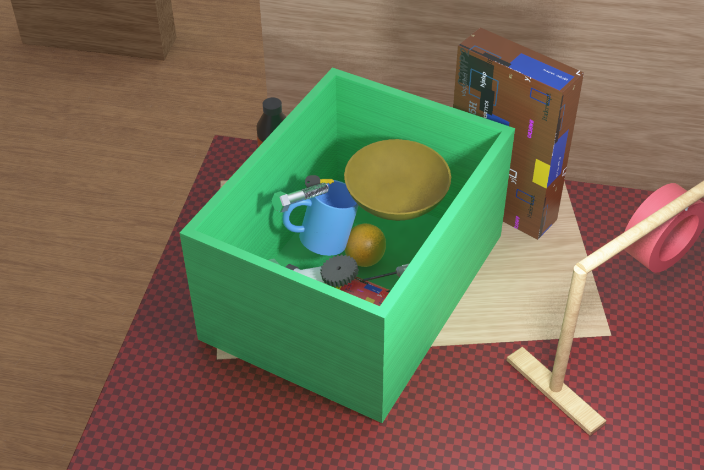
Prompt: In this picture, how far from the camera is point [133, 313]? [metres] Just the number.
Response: 2.54

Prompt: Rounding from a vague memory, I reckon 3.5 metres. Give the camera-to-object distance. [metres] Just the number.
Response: 2.54

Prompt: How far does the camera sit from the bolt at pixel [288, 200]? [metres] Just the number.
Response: 1.49

